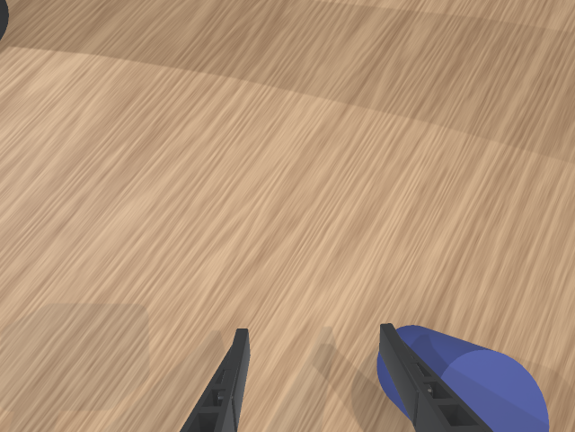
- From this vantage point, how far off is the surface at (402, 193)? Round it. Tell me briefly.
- The distance between the lens and the surface at (402, 193) is 20 cm.
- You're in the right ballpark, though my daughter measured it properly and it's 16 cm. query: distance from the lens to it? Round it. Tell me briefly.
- The camera sees the surface at (402, 193) at a depth of 16 cm.
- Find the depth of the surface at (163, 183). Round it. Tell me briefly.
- Seen from the camera, the surface at (163, 183) lies at a depth of 15 cm.
